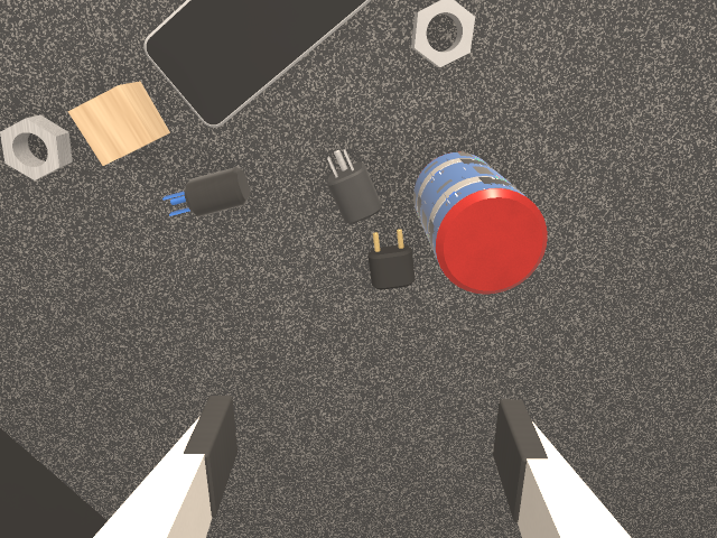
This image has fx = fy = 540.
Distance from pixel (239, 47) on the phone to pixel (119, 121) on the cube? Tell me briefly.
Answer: I'd say 96 millimeters.
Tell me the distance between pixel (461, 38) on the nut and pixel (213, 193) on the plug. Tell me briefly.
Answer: The distance is about 203 millimeters.
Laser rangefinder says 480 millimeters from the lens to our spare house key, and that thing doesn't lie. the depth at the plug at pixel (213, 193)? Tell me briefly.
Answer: The camera is 391 millimeters from the plug at pixel (213, 193).
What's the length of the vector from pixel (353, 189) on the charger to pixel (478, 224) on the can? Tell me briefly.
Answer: Straight line: 110 millimeters.
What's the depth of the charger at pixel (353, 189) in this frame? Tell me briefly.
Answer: About 389 millimeters.
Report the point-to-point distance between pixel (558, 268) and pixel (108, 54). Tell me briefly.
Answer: 384 millimeters
